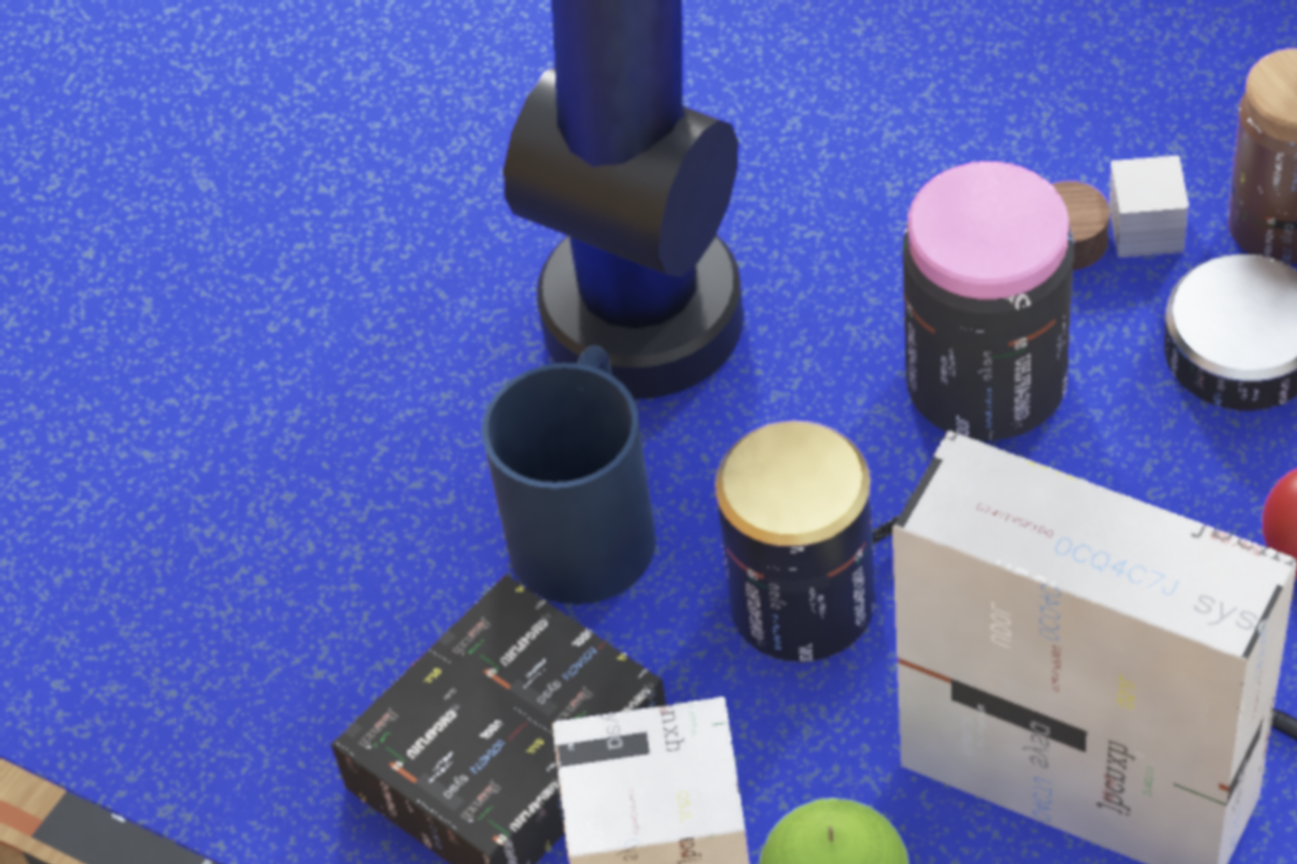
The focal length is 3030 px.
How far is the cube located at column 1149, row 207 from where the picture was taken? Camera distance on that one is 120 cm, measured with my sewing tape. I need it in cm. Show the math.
Depth = 120.0 cm, as given
There's nothing to calculate: the depth is 120.0 cm.
